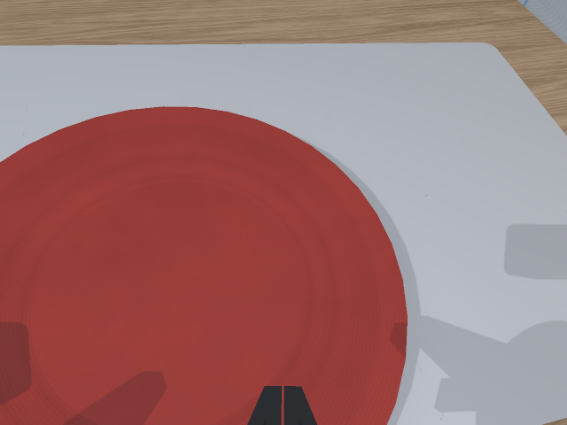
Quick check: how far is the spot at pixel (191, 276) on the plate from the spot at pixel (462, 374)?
0.15 m
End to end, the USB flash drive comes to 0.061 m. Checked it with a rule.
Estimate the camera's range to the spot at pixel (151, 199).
0.224 m
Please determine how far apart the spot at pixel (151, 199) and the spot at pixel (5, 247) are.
0.074 m
